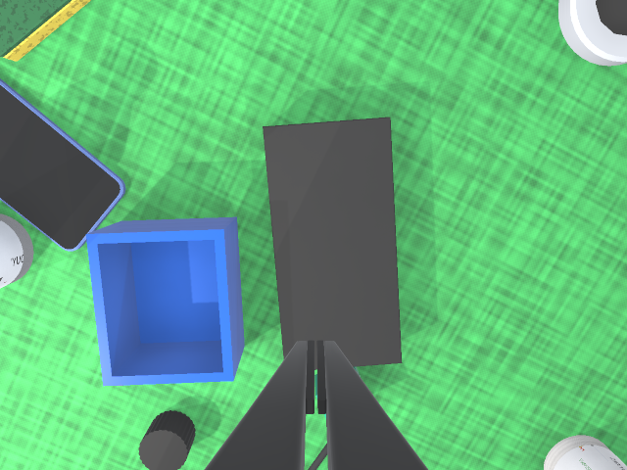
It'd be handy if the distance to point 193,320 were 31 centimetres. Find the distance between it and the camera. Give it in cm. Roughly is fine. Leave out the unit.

41

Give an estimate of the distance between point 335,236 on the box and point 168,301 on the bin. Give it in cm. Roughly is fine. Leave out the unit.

16

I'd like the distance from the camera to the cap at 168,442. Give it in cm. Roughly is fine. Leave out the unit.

40

